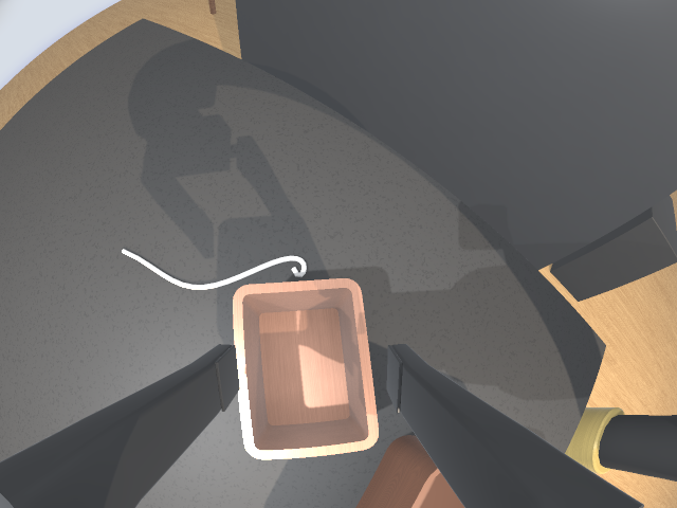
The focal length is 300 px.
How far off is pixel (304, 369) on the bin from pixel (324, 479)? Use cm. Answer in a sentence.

It comes to 9.9 cm.

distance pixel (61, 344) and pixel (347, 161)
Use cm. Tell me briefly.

About 36.3 cm.

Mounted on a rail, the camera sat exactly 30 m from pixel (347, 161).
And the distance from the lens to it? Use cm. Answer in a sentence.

I think there's been a mix-up: it looks like 30.5 cm, not 30 m.

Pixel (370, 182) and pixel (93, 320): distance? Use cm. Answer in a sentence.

The distance is about 31.5 cm.

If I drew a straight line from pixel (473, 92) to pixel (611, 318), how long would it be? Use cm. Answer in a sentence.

That's roughly 177 cm.

